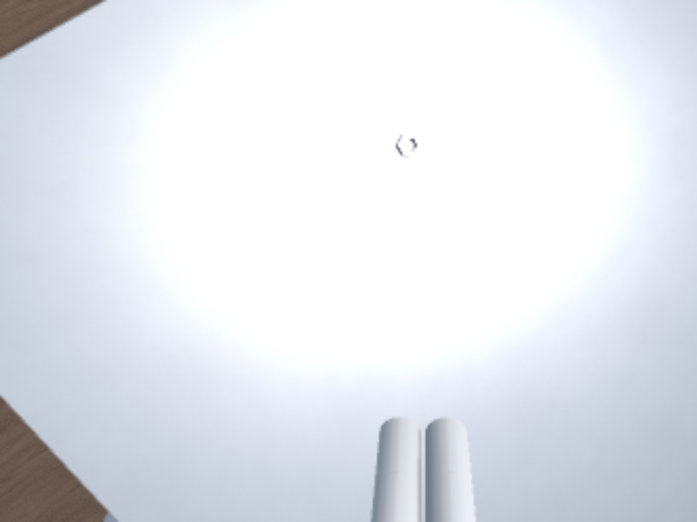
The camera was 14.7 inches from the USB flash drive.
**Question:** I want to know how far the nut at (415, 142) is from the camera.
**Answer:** 14.9 inches

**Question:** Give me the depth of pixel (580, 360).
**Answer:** 16.8 inches

